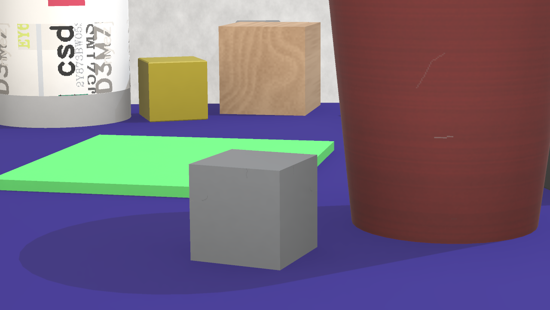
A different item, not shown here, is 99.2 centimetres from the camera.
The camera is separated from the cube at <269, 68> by 56.2 centimetres.
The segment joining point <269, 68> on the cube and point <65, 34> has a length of 10.4 centimetres.
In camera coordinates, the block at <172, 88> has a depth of 54.3 centimetres.
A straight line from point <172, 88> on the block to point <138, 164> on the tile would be 13.9 centimetres long.
